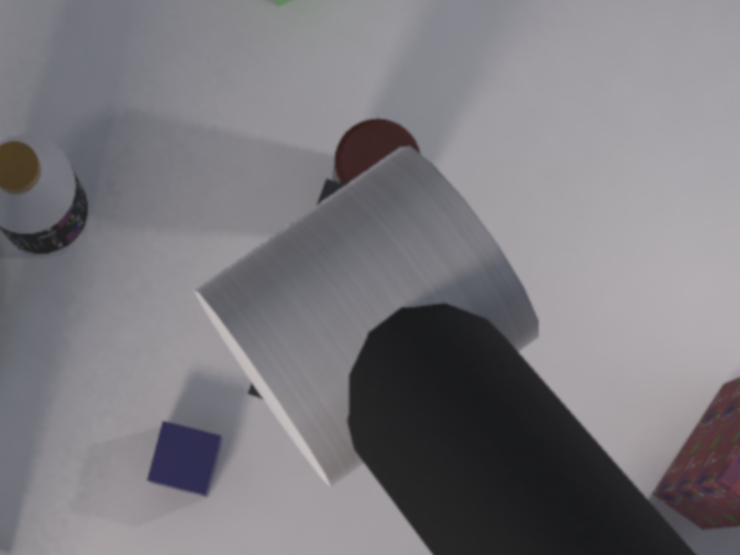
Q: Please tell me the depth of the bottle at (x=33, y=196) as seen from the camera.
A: 108.9 cm.
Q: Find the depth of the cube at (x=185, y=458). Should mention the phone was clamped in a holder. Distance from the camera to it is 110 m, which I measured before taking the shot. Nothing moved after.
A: About 114 cm, going by the photo. Is 110 m a typo?
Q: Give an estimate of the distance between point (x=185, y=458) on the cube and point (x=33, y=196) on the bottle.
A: 19.8 cm.
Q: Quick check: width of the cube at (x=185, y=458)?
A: 4 cm.
